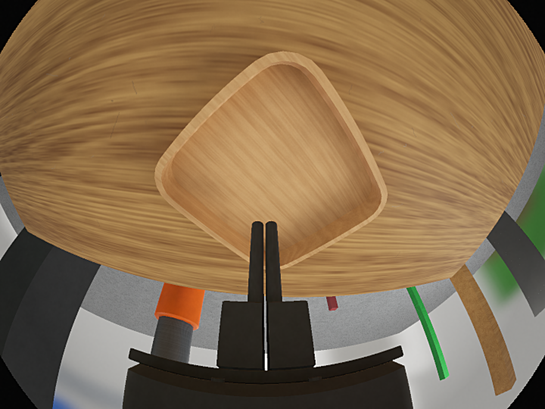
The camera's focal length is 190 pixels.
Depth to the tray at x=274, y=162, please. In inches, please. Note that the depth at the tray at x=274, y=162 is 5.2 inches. 5.2 inches
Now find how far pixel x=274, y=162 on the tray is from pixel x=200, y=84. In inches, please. approx. 2.9 inches
